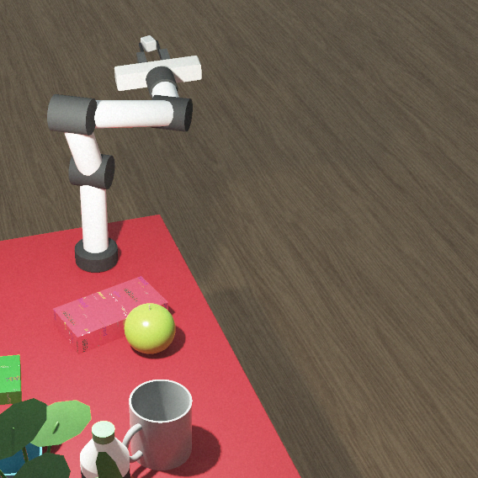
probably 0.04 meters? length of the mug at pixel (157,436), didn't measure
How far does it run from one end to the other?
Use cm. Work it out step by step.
Depth ≈ 157.7 cm
Endpoints: (156, 379), (156, 470)
Size in the image = 470 − 379 = 91 px
Focal length ≈ 1090 px
Real size = depth × size in the image / focal length = 157.7 × 91 / 1090 = 13.2 cm
